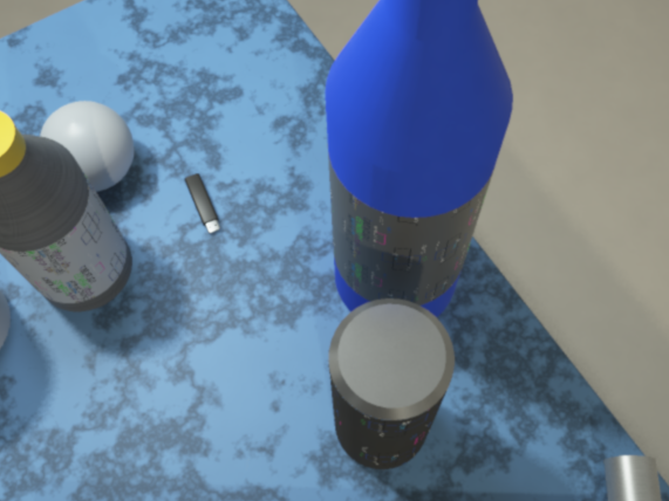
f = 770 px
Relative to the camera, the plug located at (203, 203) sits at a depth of 50 centimetres.
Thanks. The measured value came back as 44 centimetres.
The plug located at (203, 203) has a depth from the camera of 44 centimetres.
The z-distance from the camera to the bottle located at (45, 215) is 33.6 centimetres.
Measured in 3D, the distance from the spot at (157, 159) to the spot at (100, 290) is 9.3 centimetres.
